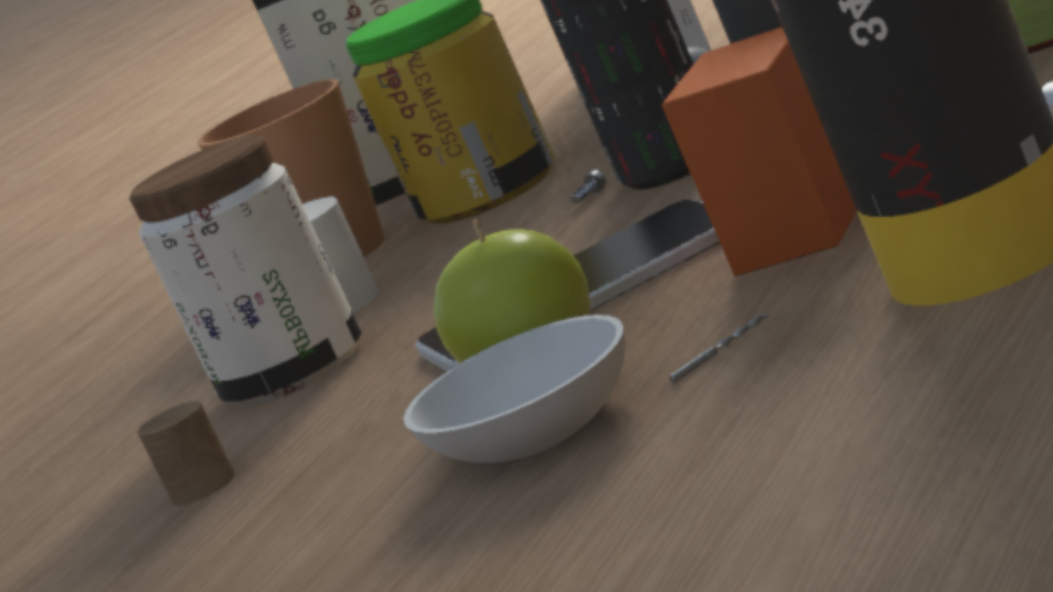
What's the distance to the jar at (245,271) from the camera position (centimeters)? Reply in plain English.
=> Seen from the camera, the jar at (245,271) lies at a depth of 122.5 centimeters.
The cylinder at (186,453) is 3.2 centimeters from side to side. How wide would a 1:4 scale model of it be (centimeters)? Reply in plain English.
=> It works out to 0.8 centimeters.
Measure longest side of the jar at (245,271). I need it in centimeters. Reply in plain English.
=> The true length of the jar at (245,271), not its pixel size, is 13.5 centimeters.
